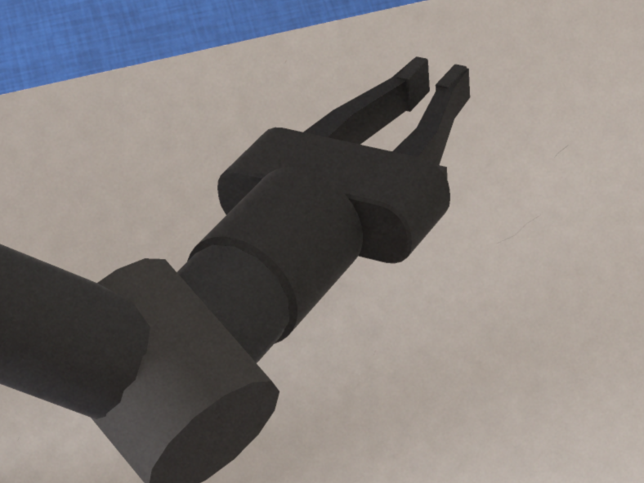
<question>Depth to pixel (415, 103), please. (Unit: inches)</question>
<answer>46.6 inches</answer>
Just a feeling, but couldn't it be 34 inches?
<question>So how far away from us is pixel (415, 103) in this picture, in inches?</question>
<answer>46.6 inches</answer>
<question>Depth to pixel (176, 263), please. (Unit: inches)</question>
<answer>51.4 inches</answer>
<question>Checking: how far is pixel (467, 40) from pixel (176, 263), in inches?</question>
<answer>9.8 inches</answer>
